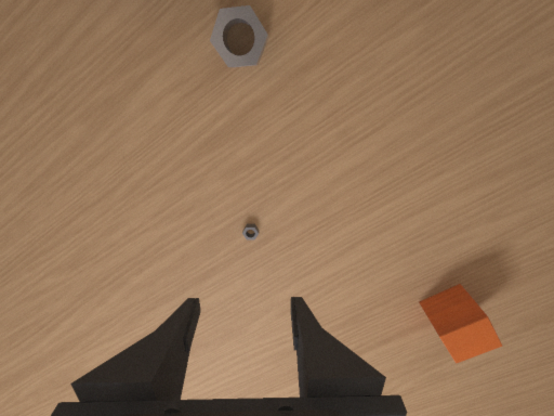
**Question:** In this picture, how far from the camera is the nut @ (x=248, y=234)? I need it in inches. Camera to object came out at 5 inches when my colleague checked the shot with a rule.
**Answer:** 5 inches

